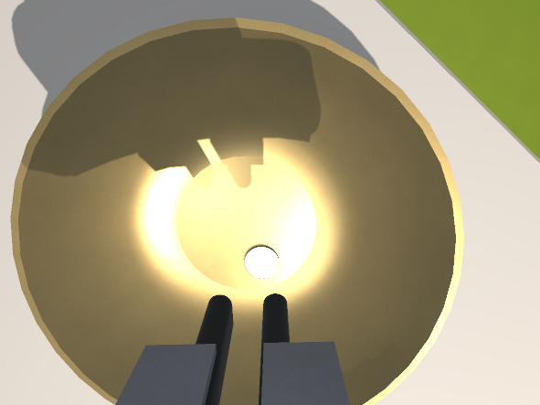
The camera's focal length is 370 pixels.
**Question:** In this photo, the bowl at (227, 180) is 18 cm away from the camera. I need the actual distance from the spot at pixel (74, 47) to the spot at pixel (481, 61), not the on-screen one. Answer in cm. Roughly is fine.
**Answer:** Approx. 86 cm.

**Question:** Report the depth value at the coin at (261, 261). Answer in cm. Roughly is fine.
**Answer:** Approx. 19 cm.

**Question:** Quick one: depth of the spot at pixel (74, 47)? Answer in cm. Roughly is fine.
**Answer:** Approx. 17 cm.

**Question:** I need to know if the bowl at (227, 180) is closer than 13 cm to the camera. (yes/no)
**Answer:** No.

